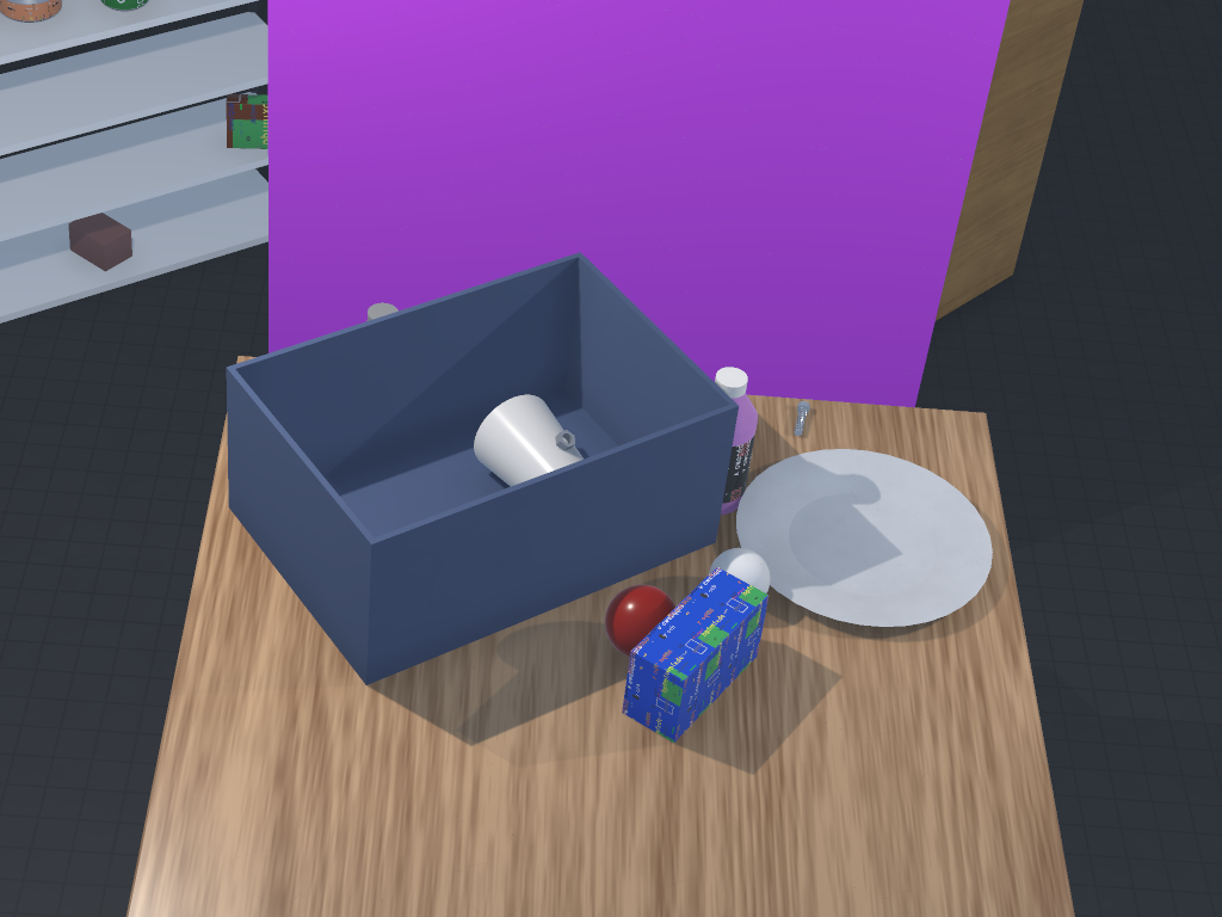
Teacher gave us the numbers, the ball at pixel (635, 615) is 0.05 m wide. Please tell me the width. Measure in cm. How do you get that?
Actual size ≈ 5.0 cm (from the question)
No estimate is needed, so the answer is 5.0 cm.
